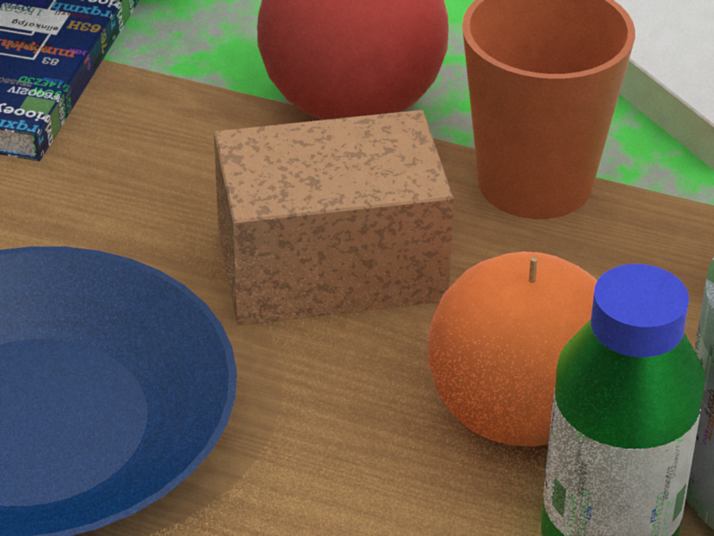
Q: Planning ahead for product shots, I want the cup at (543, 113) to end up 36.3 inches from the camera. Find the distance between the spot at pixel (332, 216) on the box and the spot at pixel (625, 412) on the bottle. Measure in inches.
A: 6.5 inches
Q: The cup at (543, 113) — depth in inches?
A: 31.5 inches
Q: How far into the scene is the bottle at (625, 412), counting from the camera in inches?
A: 25.5 inches
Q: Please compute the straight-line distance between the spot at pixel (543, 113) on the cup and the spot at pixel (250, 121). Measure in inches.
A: 6 inches
